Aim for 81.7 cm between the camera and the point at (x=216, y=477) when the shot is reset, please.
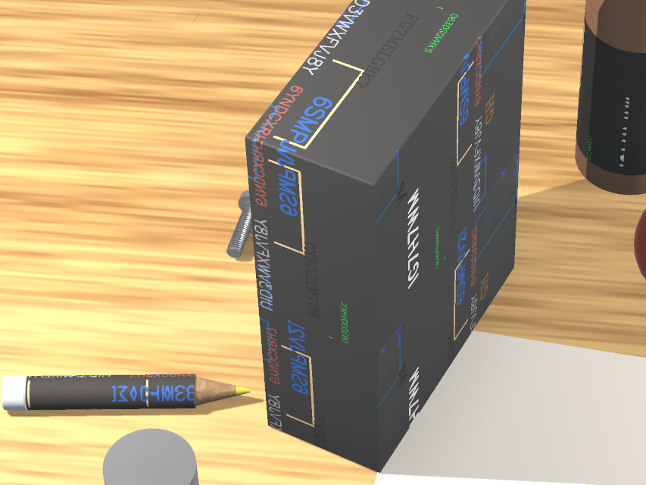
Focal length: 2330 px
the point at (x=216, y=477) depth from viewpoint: 110.9 cm
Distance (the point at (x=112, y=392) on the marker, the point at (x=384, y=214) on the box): 21.1 cm
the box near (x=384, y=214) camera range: 98.2 cm
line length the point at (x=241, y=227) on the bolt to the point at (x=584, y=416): 20.6 cm
